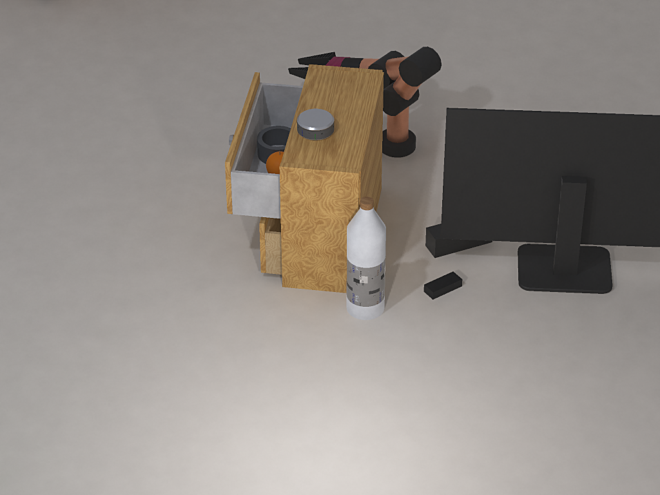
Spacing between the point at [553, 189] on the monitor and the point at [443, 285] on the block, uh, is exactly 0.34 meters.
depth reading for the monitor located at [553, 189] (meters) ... 4.15
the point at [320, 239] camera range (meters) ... 4.14
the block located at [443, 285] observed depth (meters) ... 4.22
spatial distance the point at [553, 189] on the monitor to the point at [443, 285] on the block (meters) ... 0.34
